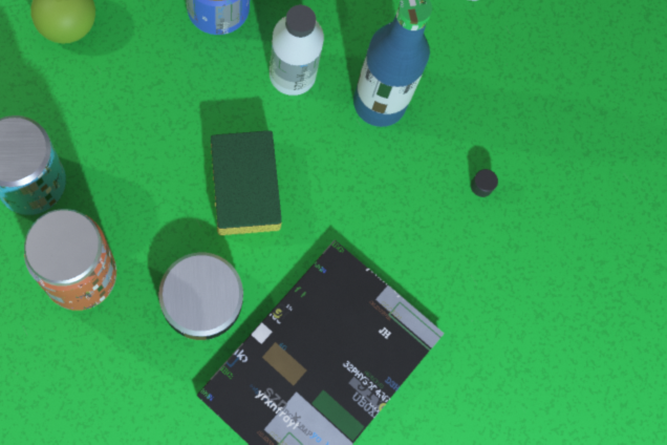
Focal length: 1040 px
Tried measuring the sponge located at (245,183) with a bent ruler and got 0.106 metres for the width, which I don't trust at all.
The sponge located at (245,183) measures 0.067 metres across.
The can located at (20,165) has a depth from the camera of 1.006 metres.
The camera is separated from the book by 1.043 metres.
